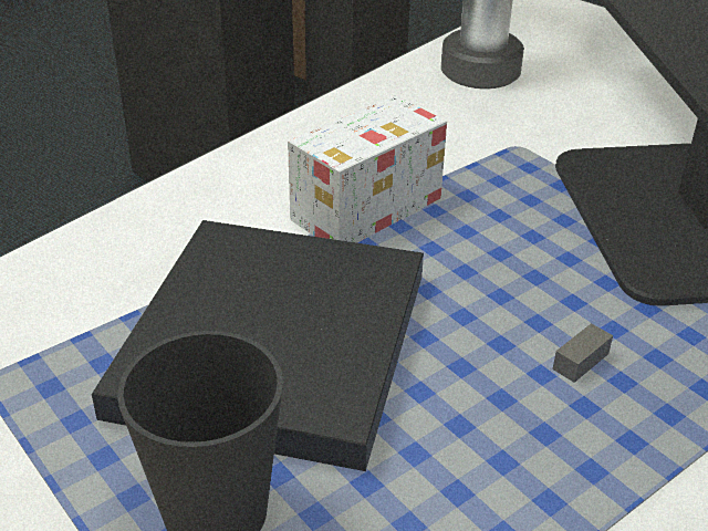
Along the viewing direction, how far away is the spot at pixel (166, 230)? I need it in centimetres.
roughly 78.4 cm

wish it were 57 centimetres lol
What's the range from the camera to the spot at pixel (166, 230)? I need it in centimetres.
roughly 78.4 cm

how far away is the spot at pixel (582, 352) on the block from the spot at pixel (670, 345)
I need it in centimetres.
roughly 7.8 cm

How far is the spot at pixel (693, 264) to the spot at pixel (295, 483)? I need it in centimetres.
roughly 36.5 cm

